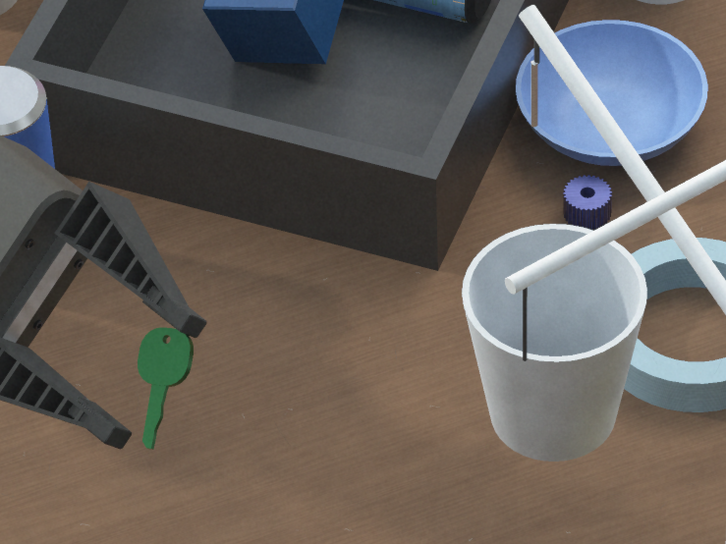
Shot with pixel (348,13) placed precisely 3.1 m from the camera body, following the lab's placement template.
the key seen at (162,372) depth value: 2.33 m
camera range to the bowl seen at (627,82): 3.04 m
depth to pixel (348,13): 3.1 m
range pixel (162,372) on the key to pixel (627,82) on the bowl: 0.8 m
